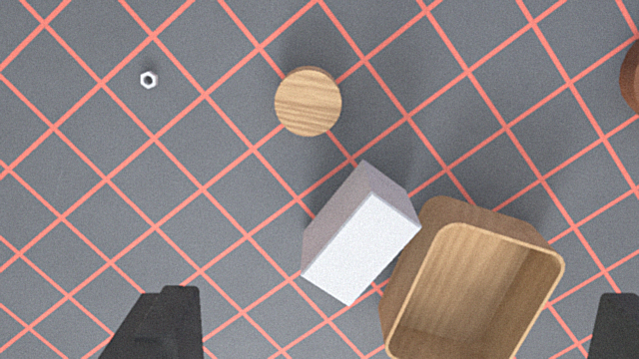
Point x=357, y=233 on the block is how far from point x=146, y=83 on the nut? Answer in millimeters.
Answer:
169
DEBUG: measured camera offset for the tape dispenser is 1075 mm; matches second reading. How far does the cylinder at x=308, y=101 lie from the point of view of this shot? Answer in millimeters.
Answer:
301
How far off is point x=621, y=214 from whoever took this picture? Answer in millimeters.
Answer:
350
